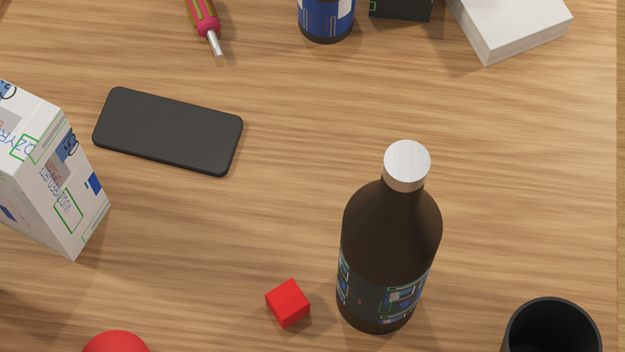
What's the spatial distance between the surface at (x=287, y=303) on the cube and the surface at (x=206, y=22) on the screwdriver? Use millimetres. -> 310 millimeters.
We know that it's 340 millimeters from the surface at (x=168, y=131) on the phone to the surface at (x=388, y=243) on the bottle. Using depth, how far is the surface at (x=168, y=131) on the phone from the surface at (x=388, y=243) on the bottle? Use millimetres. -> 340 millimeters.
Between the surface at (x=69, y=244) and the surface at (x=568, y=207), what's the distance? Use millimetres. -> 471 millimeters.
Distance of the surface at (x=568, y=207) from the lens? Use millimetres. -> 913 millimeters.
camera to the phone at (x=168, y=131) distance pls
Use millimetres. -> 935 millimeters.
